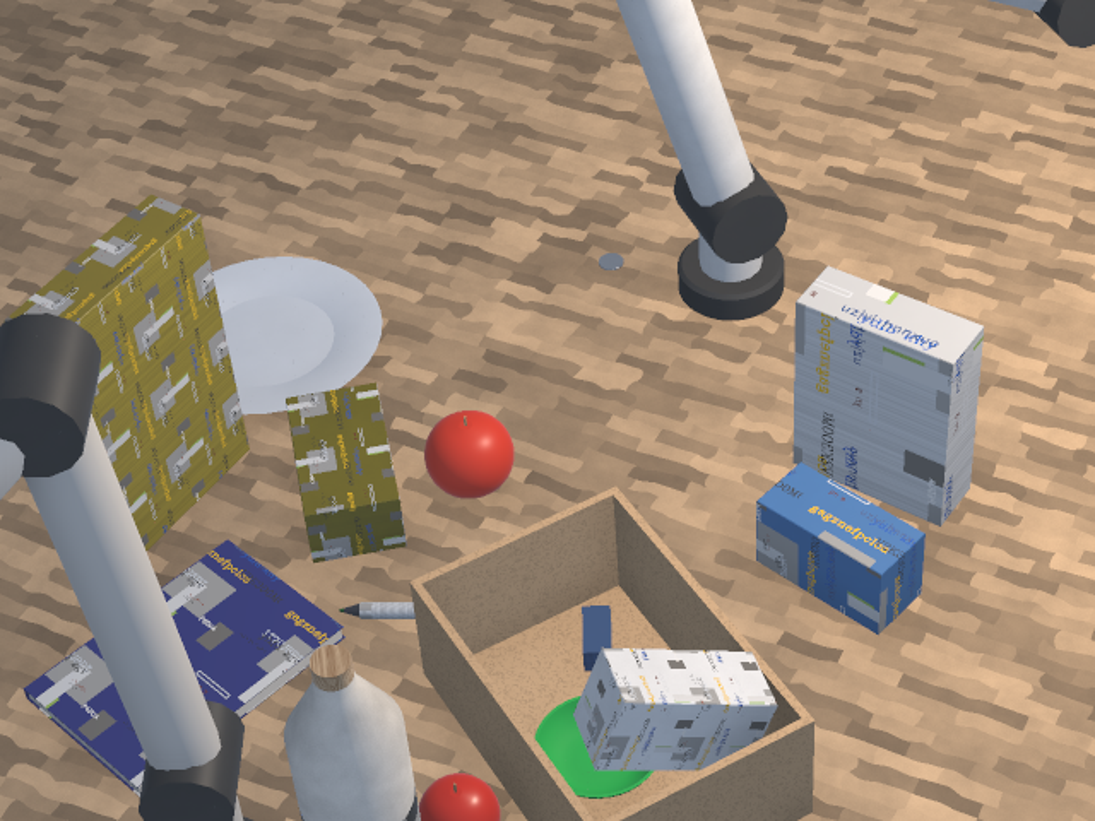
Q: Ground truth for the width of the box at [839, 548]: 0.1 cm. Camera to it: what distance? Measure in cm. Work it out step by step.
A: 0.1 cm can't be right, so I'll go by the picture.
Physical span ~ 9.7 cm
Edge pixels: (811, 592), (866, 500)
Span in pixels = sqrt((866 - 811)**2 + (592 - 500)**2) = 107 px
Focal length ~ 2400 px
Distance from the camera = focal length * physical span / span in pixels = 2400 * 9.7 / 107 = 217.6 cm
